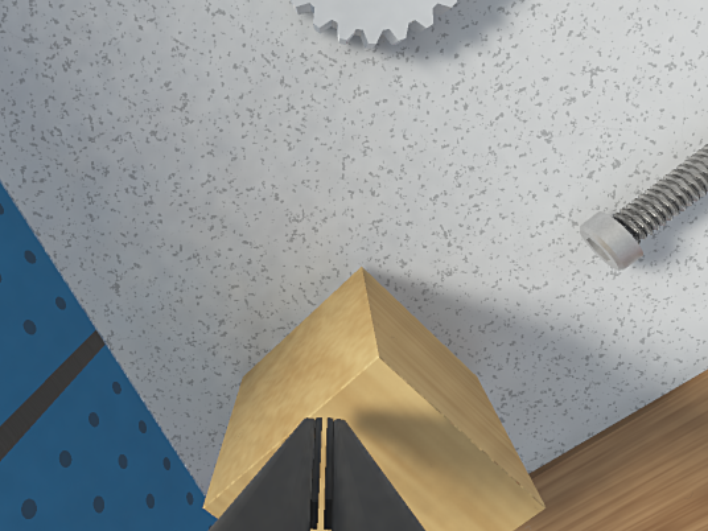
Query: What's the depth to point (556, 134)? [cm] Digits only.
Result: 15.7
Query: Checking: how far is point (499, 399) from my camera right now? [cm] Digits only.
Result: 18.9
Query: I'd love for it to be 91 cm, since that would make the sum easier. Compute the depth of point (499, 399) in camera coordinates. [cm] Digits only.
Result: 18.9
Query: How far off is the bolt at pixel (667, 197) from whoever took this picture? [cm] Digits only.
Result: 15.2
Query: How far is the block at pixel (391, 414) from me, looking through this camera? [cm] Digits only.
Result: 11.6
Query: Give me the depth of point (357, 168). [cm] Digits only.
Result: 15.7
